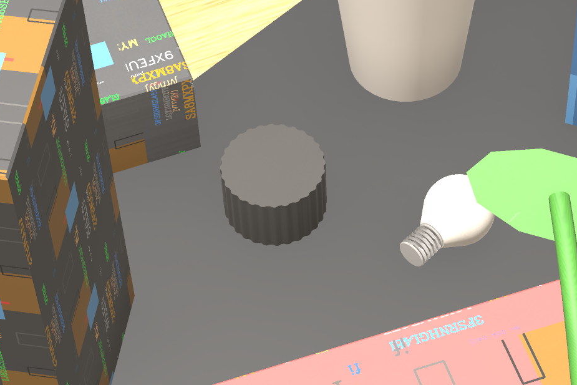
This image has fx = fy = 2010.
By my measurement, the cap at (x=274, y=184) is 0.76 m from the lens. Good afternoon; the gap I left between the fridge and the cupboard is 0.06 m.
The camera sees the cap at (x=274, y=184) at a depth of 0.76 m.
